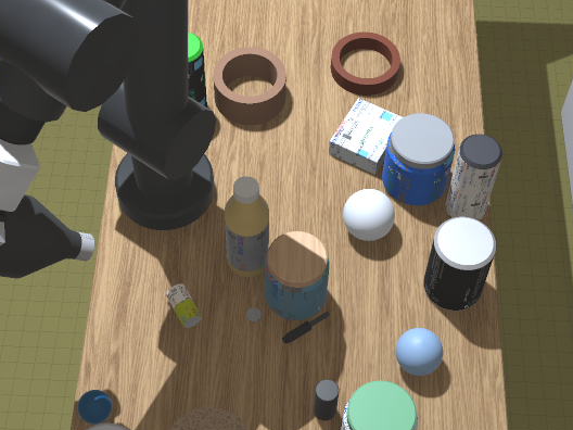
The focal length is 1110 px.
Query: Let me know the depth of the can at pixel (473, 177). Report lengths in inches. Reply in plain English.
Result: Looks like 53.7 inches.
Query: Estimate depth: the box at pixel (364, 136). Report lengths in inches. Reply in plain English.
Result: Approximately 58.9 inches.
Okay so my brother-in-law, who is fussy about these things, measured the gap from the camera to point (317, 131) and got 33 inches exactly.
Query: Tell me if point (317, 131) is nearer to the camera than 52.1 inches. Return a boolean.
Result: True
